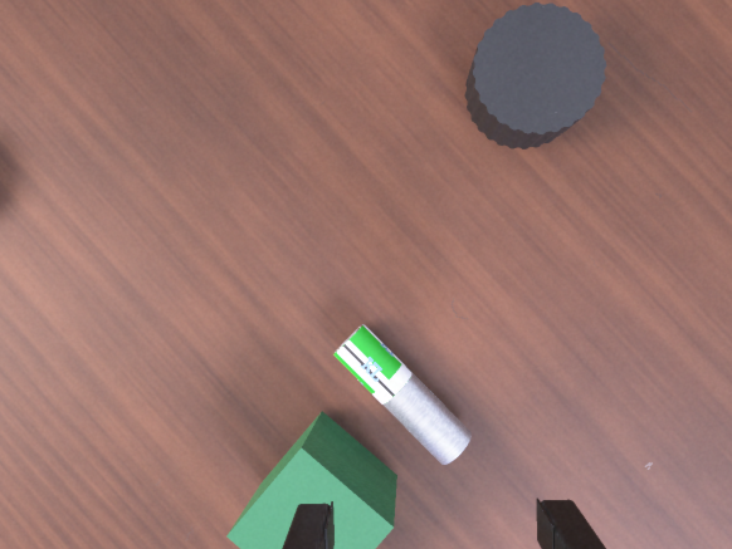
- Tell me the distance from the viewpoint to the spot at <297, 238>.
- 23.2 centimeters.
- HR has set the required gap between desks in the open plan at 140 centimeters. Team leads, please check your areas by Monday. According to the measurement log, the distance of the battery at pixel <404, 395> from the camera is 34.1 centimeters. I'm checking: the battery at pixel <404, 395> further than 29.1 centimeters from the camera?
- Yes.
